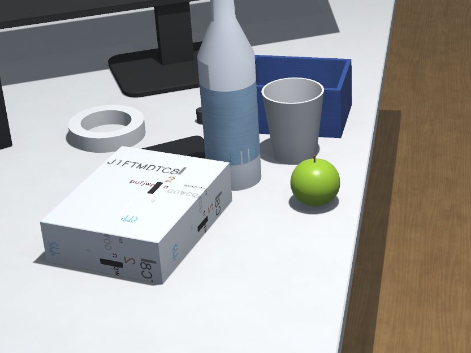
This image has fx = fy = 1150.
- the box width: 0.19 metres
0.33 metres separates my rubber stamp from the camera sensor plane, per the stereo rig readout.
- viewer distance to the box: 1.42 metres
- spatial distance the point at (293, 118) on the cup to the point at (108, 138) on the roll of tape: 0.29 metres
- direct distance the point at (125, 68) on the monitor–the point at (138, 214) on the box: 0.58 metres
